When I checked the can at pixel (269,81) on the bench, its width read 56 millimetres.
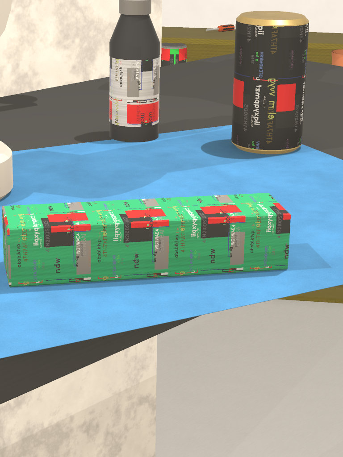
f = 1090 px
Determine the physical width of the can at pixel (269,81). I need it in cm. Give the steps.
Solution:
Real span ≈ 5.6 cm (as stated)
No estimate is needed, so the answer is 5.6 cm.
